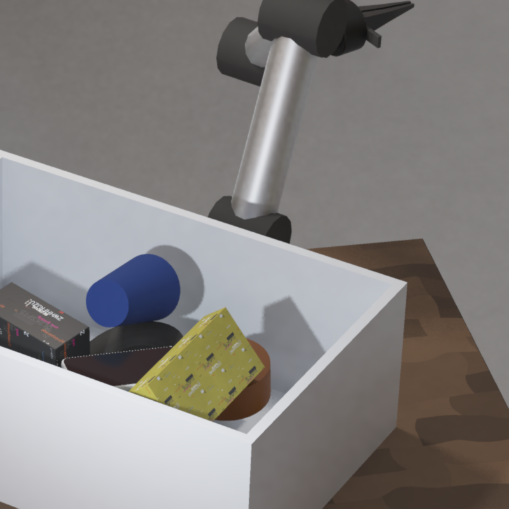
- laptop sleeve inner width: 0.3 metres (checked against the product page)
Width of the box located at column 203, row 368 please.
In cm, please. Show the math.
Depth: about 383.9 cm
Opposite edges: (174, 346), (230, 402)
Span in pixels = sqrt((230 - 174)^2 + (402 - 346)^2) = 79 px
Focal length: about 3190 px
Real span = depth * span in pixels / focal length = 383.9 * 79 / 3190 = 9.5 cm
